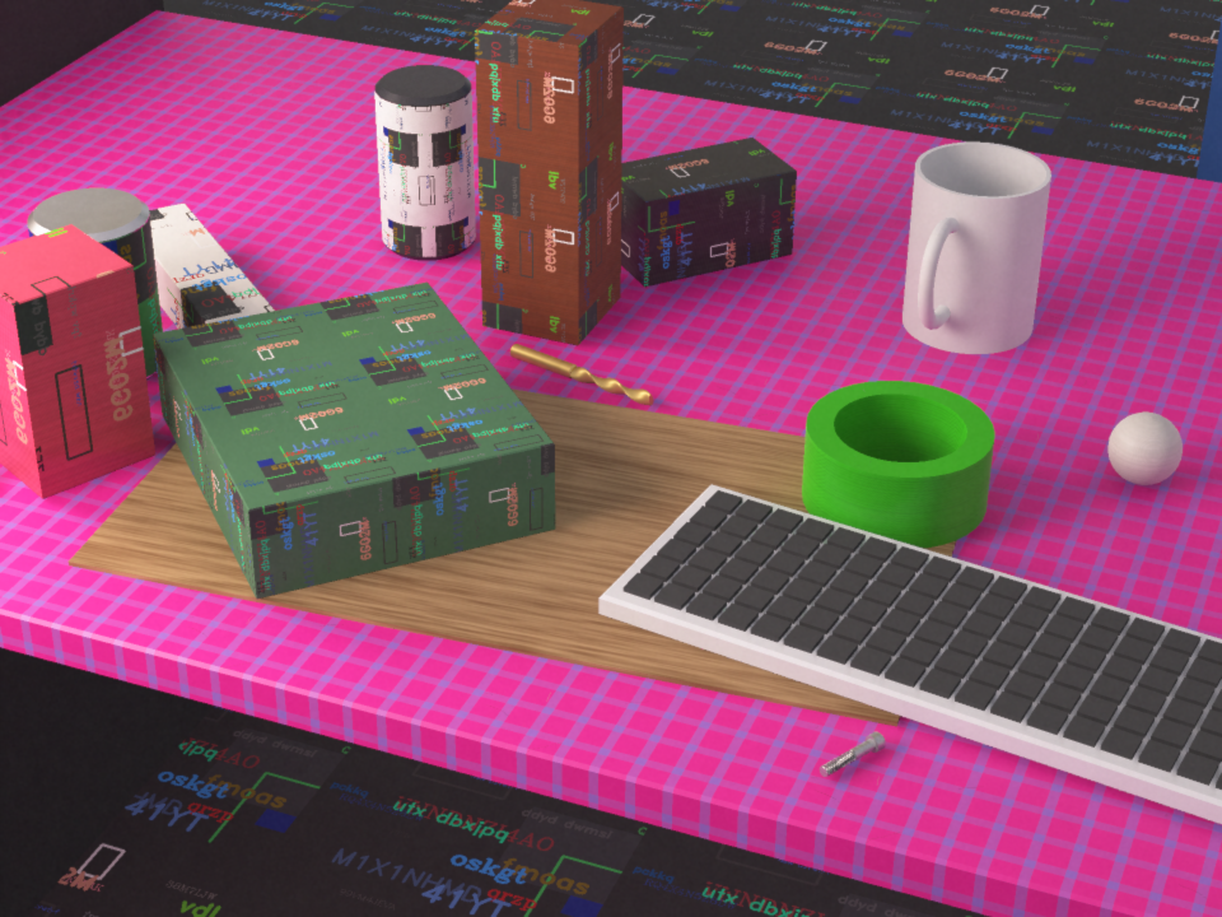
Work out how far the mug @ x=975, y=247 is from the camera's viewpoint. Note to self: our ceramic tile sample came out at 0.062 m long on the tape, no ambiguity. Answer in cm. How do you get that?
Real size ≈ 14.1 cm
Edges: (963, 353), (986, 143)
Size in the image = √((986 - 963)² + (353 - 143)²) = 211 px
Focal length ≈ 2240 px
Depth = focal length · real size / size in the image = 2240 · 14.1 / 211 = 149.7 cm
